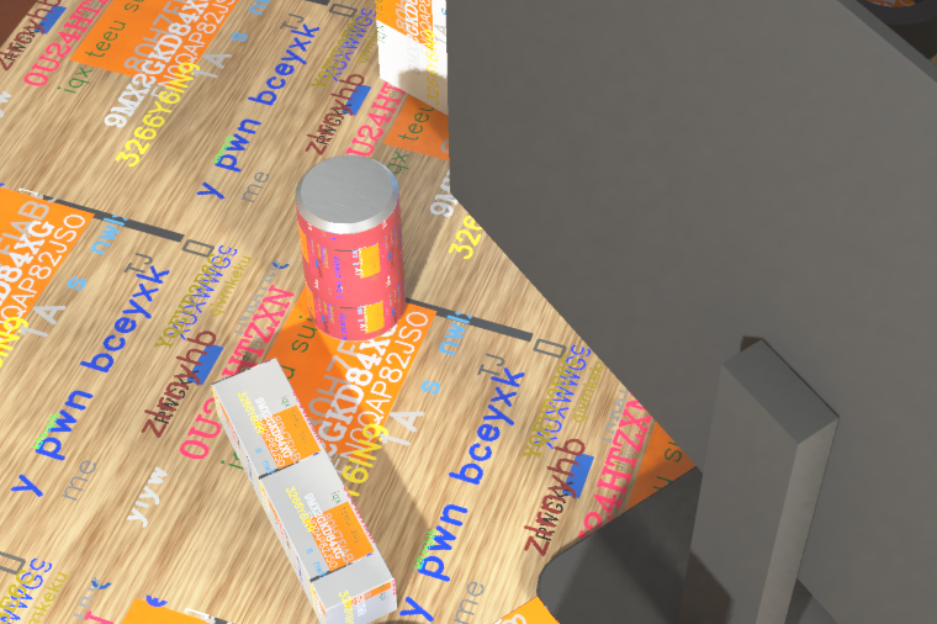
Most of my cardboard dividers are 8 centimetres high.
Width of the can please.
6.3 centimetres.
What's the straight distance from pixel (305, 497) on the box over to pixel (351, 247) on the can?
15.7 centimetres.
